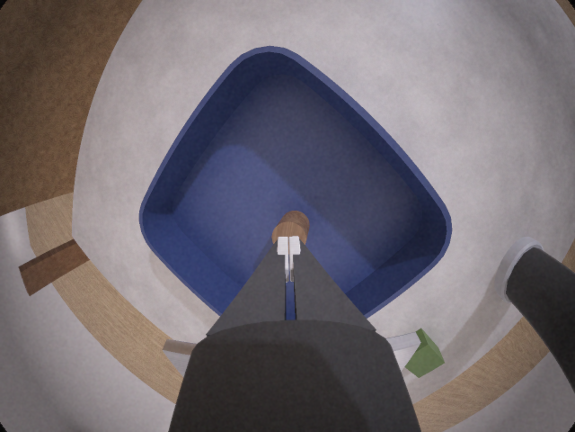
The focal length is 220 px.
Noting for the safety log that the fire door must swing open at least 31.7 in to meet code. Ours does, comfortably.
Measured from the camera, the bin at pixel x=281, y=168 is 7.6 in away.
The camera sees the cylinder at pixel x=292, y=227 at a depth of 6.7 in.
